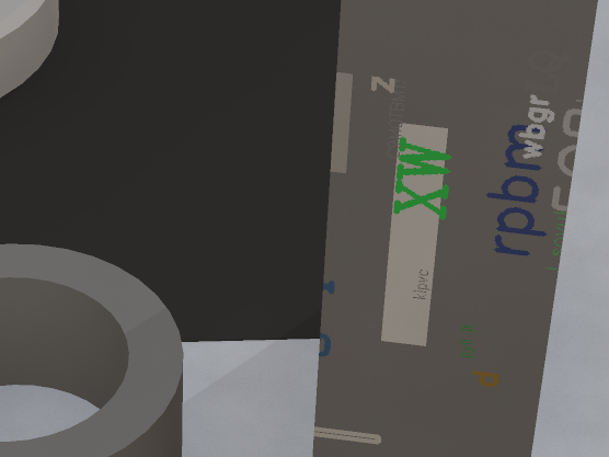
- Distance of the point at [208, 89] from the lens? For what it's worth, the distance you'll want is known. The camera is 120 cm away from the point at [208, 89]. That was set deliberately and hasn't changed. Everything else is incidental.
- 120 cm.
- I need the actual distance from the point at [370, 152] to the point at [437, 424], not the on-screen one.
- 11.3 cm.
